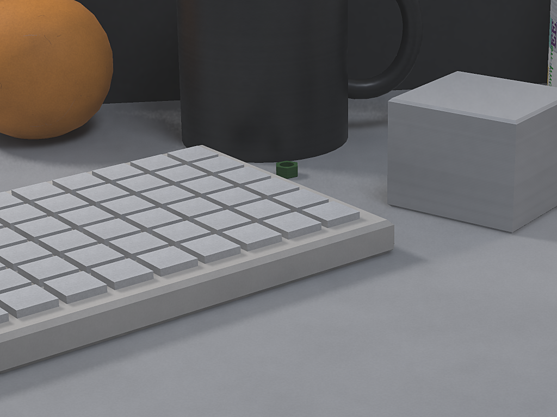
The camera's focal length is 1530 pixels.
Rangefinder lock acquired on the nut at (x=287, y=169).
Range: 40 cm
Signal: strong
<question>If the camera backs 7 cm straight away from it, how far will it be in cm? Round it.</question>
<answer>47 cm</answer>
